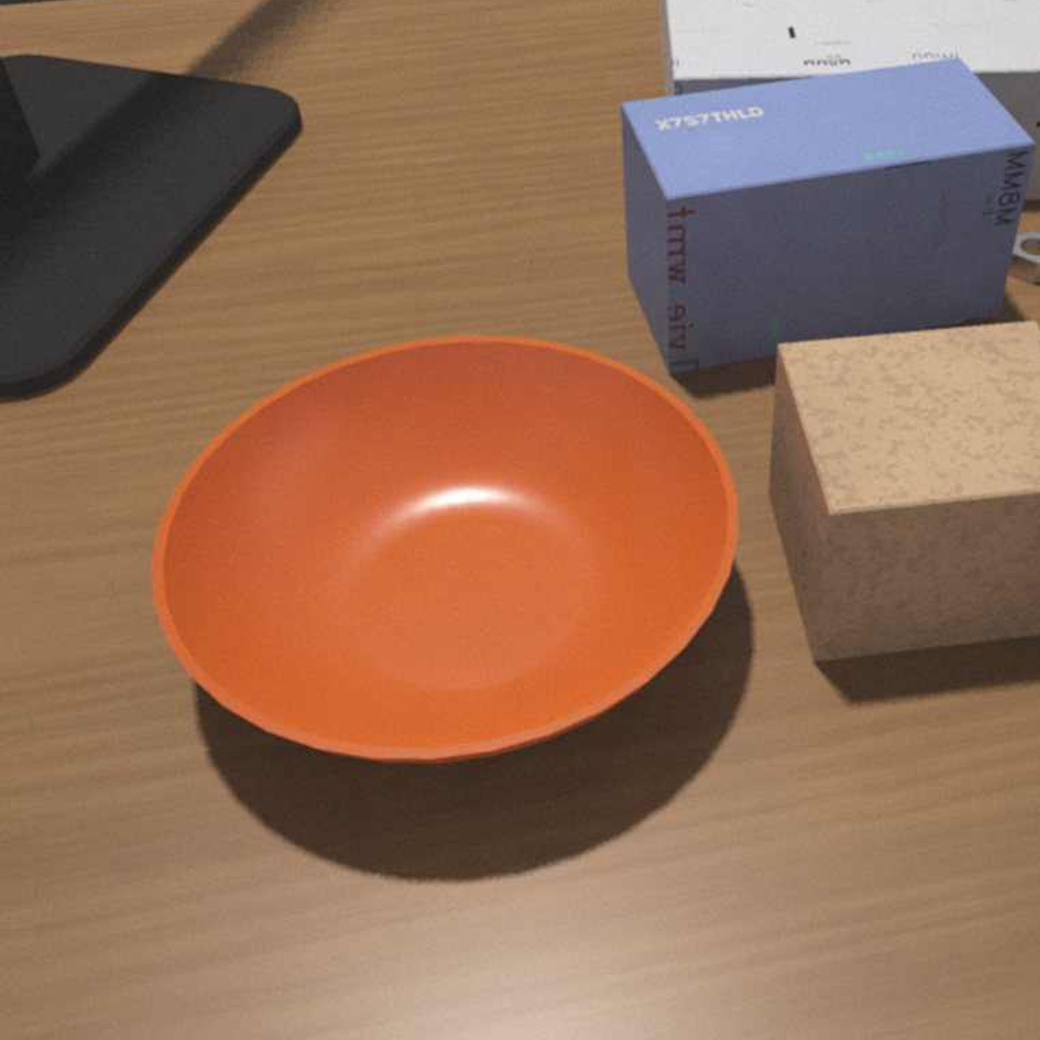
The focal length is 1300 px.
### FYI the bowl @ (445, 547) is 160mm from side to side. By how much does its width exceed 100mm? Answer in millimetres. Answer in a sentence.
It works out to 60mm.

